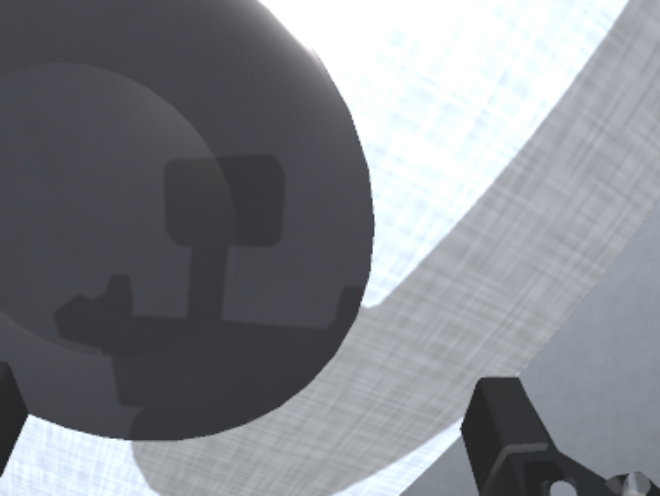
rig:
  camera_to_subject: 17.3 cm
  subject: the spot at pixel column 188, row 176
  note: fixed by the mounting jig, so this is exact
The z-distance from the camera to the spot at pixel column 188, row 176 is 17.3 cm.
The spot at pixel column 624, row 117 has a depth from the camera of 16.3 cm.
